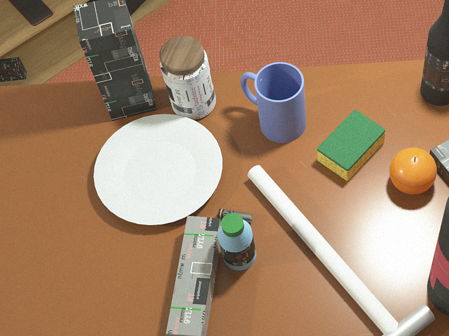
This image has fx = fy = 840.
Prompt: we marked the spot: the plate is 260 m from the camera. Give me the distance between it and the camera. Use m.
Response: About 1.29 m, going by the photo. Is 260 m a typo?

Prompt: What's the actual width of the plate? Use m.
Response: About 0.2 m

